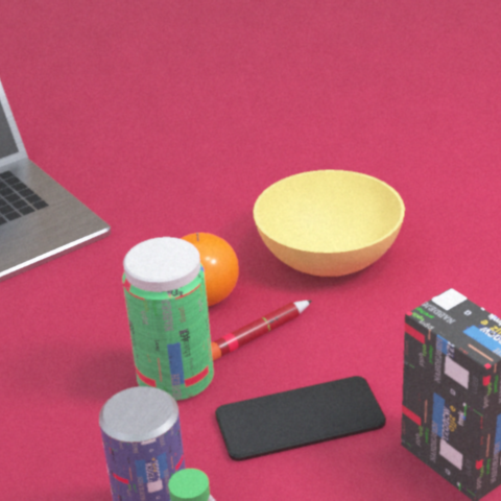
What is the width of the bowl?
16.5 cm
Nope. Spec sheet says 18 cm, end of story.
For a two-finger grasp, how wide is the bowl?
18 cm
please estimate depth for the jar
116.2 cm
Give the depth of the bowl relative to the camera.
148.8 cm
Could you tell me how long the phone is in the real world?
16.8 cm
